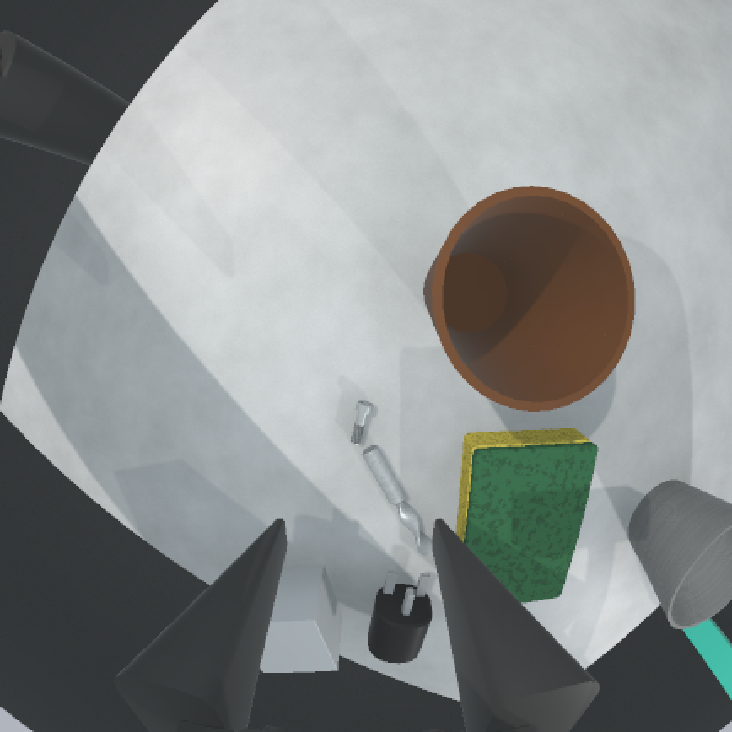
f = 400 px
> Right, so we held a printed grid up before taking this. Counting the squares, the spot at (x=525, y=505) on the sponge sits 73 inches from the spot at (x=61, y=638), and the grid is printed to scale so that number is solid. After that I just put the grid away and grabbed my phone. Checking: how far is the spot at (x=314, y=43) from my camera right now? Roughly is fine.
7 inches.
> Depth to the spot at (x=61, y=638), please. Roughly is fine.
40 inches.
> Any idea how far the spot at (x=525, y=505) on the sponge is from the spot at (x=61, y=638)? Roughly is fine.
73 inches.
